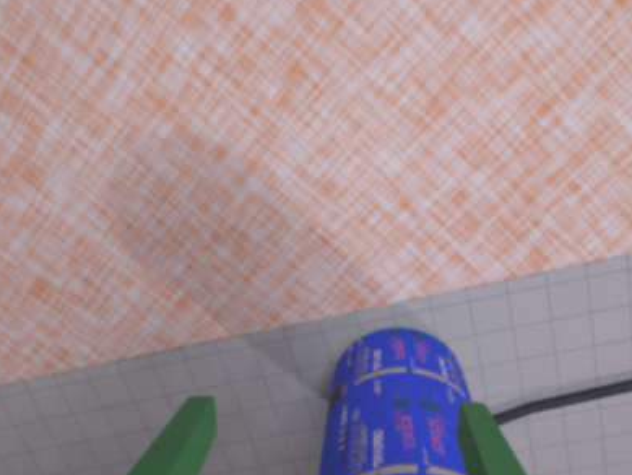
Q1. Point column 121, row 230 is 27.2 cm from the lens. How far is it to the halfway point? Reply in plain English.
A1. That would be 13.6 cm.

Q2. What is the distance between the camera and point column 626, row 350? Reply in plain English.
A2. That's 25.6 cm.

